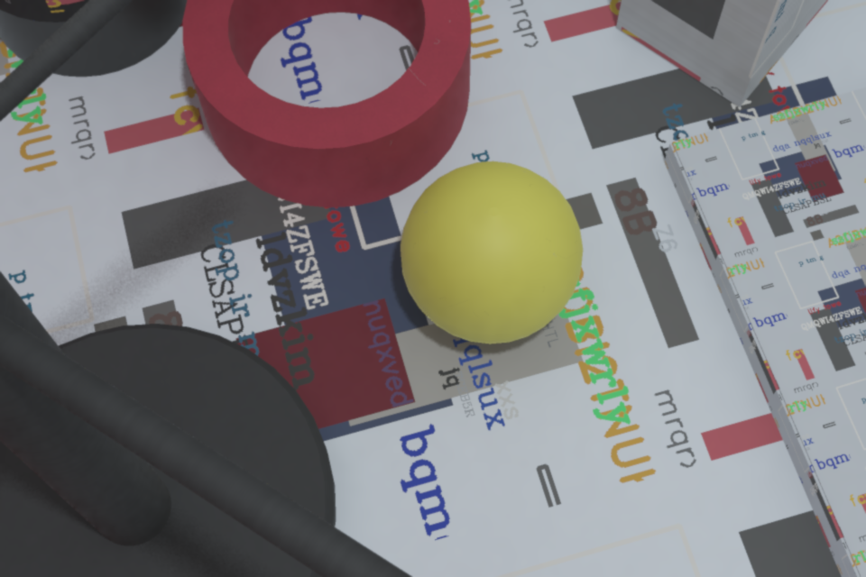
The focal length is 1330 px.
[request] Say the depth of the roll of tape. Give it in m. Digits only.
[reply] 0.491
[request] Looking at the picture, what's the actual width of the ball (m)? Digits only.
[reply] 0.065
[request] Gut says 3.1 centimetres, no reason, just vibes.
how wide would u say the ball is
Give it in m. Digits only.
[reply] 0.065
